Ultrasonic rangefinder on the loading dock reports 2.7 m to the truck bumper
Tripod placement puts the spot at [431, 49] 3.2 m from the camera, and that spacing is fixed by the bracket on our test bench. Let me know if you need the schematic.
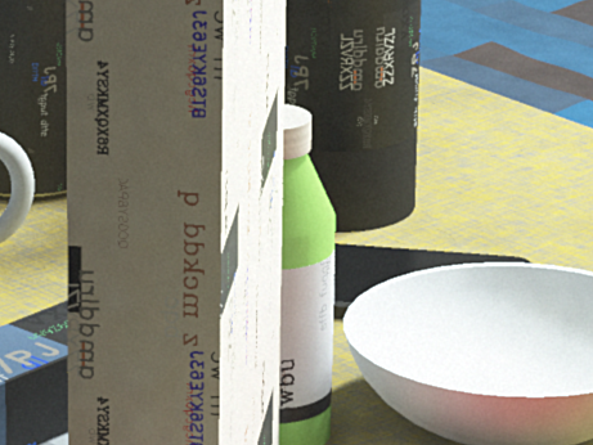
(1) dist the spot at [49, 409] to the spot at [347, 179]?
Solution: 0.2 m
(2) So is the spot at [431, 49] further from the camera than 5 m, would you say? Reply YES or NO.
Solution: NO
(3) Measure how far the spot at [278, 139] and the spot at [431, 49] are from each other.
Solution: 1.9 m
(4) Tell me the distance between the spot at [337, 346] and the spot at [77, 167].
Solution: 0.3 m
